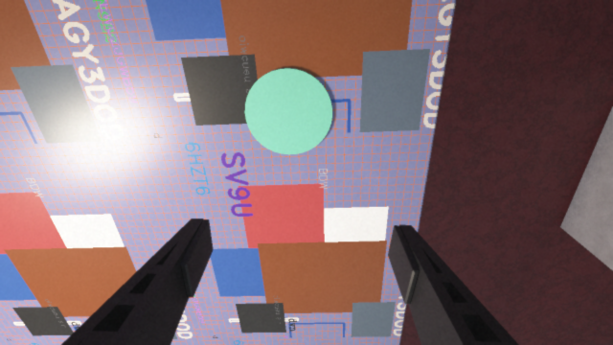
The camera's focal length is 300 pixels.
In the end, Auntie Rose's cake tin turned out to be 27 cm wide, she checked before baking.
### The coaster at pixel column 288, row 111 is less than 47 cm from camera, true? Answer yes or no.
yes

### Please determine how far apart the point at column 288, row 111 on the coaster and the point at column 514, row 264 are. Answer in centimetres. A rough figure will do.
About 173 cm.

